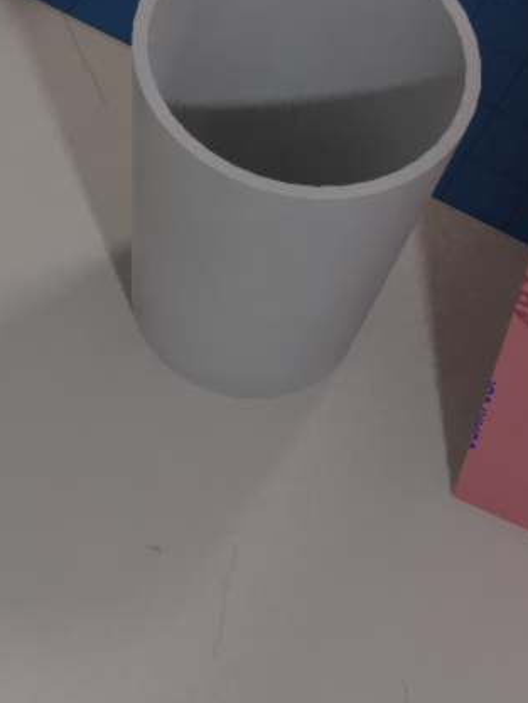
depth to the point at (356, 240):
97.3 cm.
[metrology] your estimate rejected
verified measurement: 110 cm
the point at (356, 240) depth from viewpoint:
110 cm.
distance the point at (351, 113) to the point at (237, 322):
6.1 cm.
